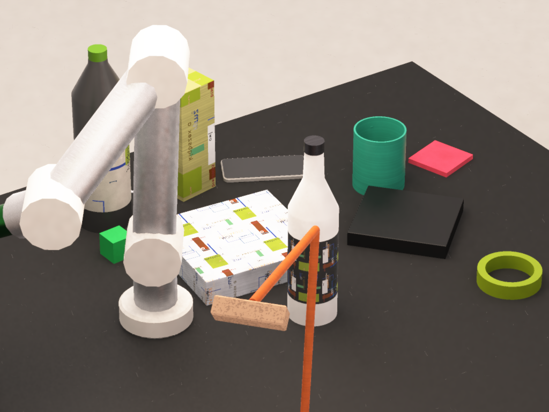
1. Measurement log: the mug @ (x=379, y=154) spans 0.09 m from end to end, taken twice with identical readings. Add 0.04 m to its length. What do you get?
That would be 0.13 m.
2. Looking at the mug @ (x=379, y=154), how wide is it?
0.06 m
